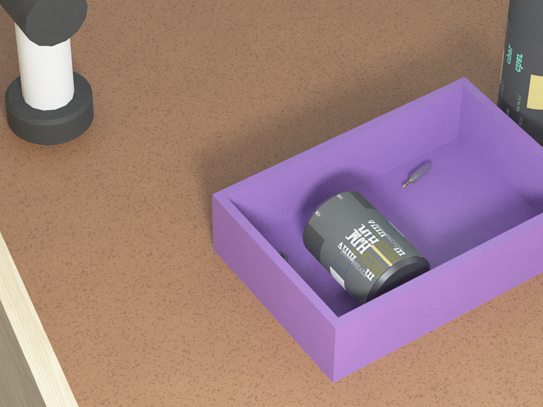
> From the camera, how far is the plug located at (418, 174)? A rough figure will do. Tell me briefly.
About 198 centimeters.
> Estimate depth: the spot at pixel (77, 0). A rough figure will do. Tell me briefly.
Its depth is about 192 centimeters.
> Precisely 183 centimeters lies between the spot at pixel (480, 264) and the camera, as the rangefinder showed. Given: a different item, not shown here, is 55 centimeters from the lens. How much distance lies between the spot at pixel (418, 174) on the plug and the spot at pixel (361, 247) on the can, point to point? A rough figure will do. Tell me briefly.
I get 18 centimeters.
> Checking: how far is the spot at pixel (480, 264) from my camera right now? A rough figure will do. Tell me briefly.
183 centimeters, going by the figure you gave.
